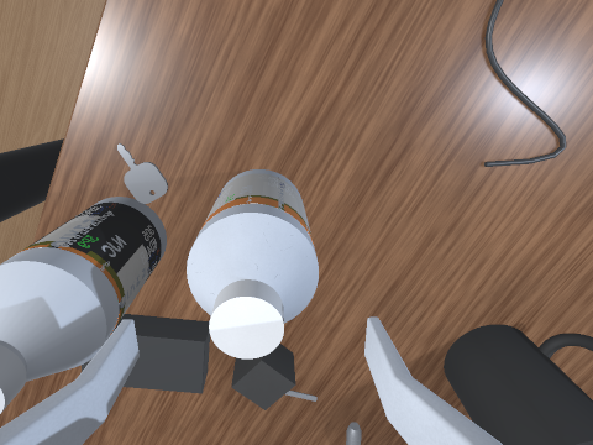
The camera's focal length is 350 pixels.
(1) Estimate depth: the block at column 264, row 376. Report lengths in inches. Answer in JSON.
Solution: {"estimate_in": 11.2}
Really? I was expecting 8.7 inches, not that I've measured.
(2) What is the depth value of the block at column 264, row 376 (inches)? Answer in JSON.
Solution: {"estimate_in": 11.2}
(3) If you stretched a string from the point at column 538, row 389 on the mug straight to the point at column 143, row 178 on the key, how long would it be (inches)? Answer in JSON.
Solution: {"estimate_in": 12.6}
